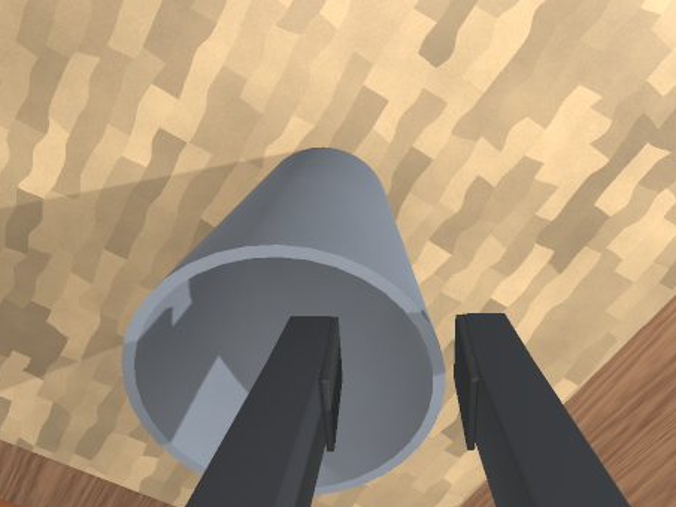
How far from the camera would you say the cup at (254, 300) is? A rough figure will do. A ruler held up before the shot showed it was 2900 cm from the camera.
Roughly 20 cm. The 2900 cm figure must have the wrong number or unit.
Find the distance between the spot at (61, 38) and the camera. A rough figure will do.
20 cm.
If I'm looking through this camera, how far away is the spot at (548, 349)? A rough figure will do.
26 cm.
